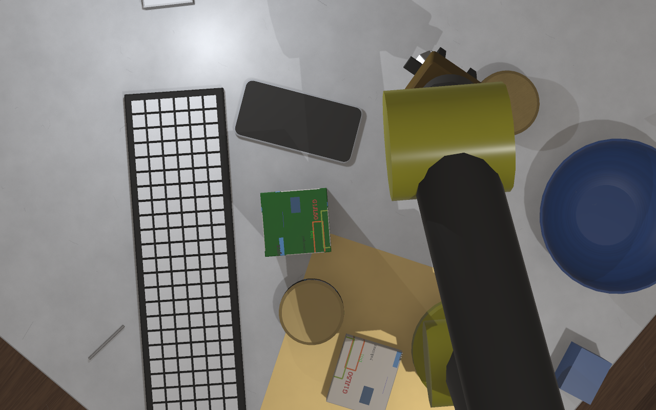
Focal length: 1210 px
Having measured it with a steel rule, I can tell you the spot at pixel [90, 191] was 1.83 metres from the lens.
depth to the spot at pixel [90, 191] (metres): 1.83
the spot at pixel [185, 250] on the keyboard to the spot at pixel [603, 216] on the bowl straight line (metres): 0.63
